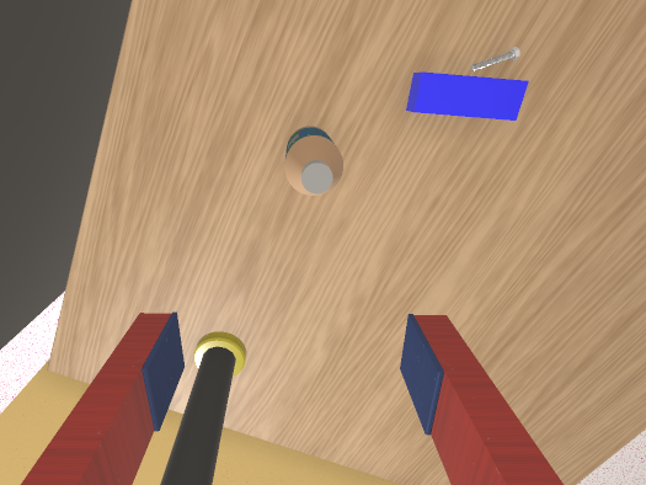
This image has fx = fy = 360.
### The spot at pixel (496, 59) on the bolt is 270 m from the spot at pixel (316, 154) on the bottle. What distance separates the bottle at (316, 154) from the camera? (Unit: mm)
357 millimeters.

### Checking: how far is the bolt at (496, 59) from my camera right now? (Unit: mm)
455 millimeters.

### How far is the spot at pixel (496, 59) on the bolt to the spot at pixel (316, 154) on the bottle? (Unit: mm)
It looks closer to 270 millimeters, so I'd double-check that 270 m.

